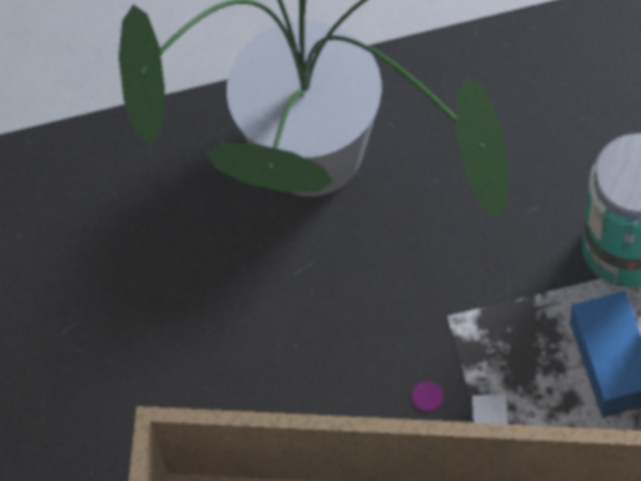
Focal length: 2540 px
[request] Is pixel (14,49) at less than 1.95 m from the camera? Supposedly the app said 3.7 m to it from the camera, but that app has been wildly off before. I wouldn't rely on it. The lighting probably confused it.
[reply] no
